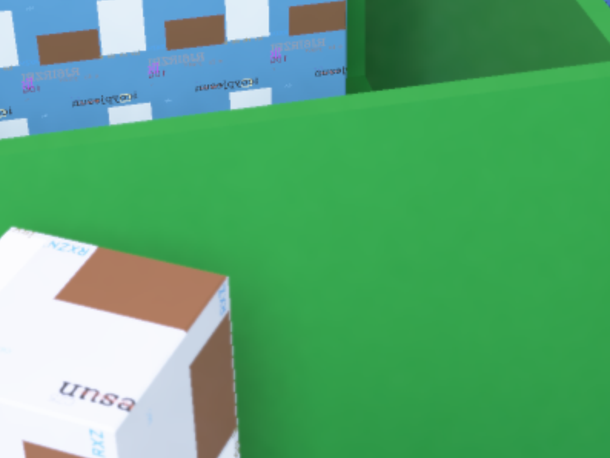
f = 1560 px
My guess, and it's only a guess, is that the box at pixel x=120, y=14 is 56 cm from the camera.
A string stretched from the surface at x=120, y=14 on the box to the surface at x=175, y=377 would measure 37.6 cm.
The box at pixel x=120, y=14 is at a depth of 77.3 cm.
